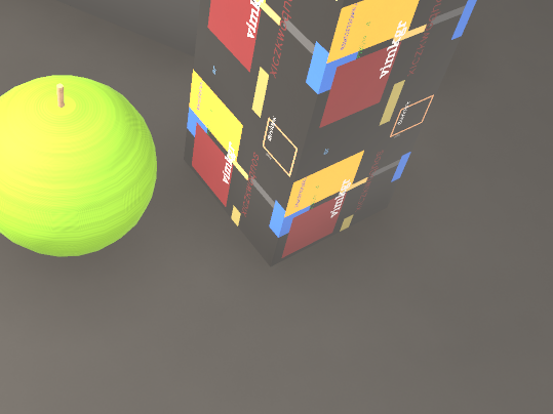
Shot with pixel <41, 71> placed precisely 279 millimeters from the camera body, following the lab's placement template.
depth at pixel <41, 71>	279 millimeters
